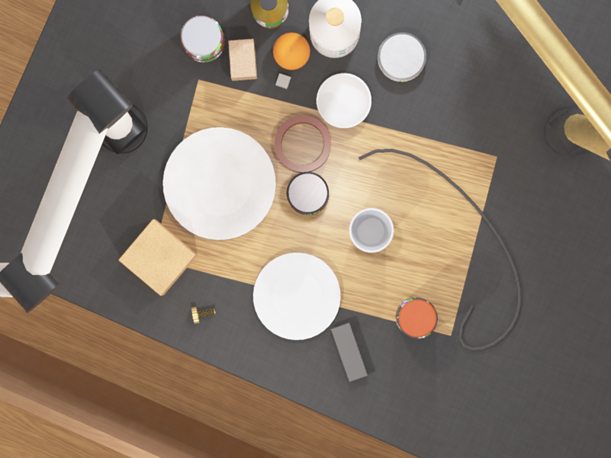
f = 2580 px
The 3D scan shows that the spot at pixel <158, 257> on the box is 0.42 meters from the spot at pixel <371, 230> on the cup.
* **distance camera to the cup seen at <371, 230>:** 4.99 meters
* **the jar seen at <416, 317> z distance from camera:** 4.86 meters
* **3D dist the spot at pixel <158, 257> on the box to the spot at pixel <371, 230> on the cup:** 0.42 meters
